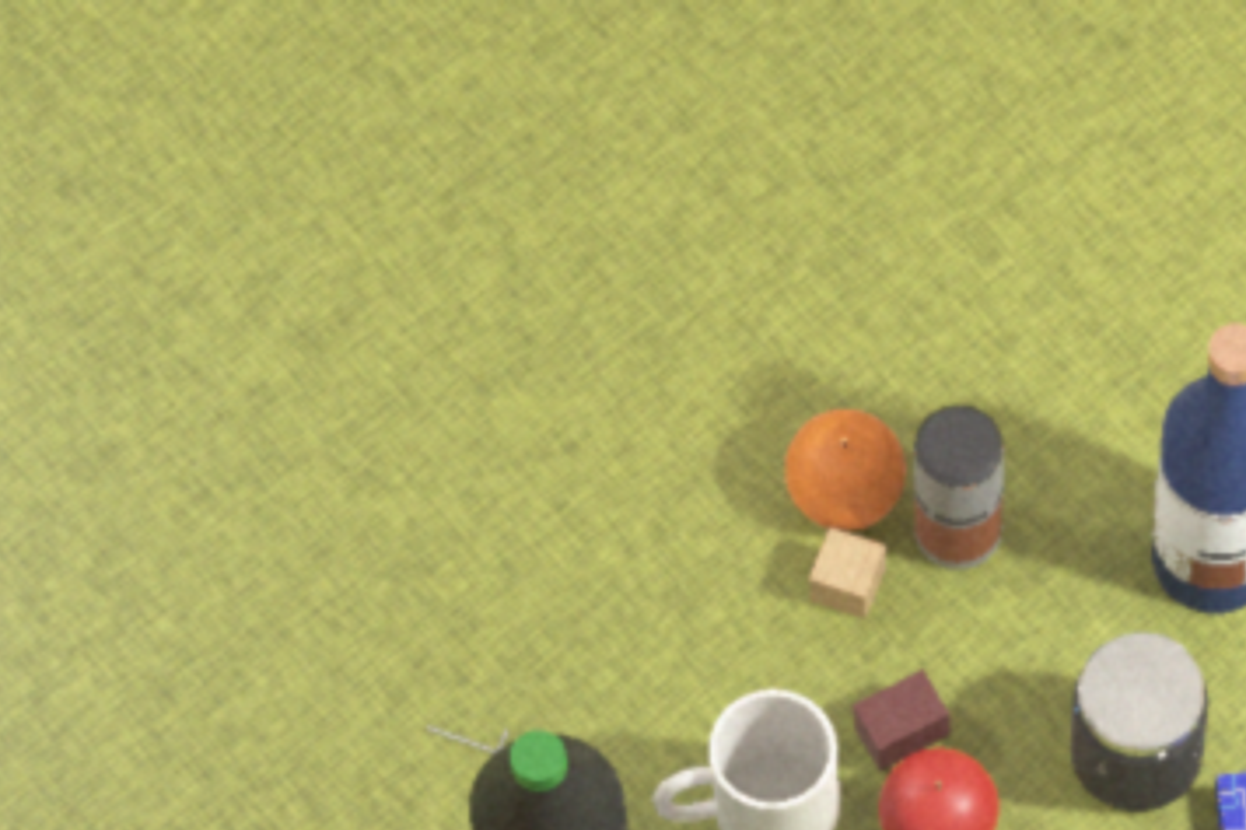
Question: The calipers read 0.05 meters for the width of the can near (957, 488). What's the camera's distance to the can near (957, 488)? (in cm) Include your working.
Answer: Real span = 5.0 cm (as stated)
Edges: (915, 488), (1002, 488)
Span in pixels = 1002 - 915 = 87 px
Focal length ≈ 6170 px
Distance = focal length × real span / span in pixels = 6170 × 5.0 / 87 = 354.6 cm
